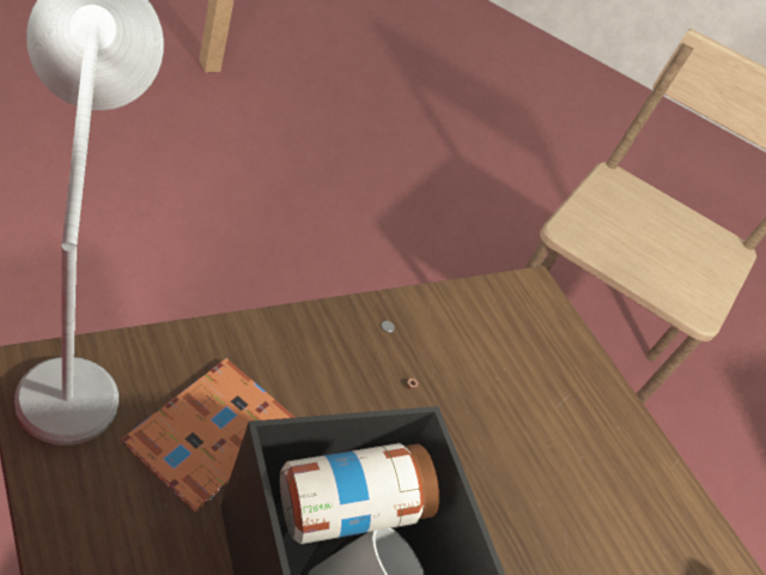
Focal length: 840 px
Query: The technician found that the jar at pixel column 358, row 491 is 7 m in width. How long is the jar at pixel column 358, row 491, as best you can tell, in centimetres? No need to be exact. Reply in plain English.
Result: Looks like 14 cm.
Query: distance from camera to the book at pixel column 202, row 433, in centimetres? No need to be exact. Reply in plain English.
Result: I'd estimate 97 cm.
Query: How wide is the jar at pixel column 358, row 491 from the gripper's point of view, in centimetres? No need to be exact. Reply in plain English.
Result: Roughly 7 cm. The 7 m figure must have the wrong number or unit.
